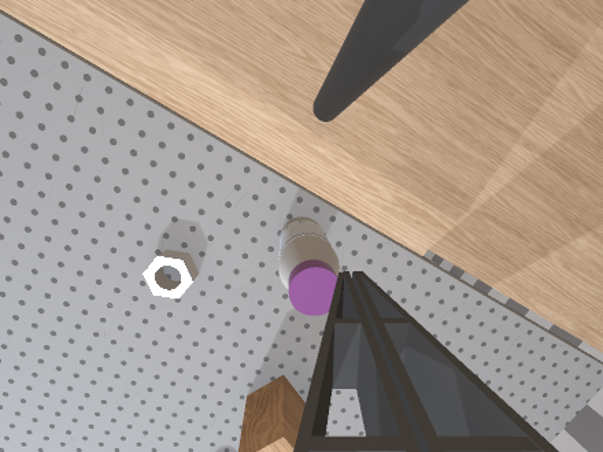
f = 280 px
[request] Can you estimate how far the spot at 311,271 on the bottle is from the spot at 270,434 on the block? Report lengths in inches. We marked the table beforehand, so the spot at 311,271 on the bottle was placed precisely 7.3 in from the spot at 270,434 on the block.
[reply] 7.3 in
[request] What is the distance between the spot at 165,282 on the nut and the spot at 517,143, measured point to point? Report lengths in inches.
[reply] About 48 in
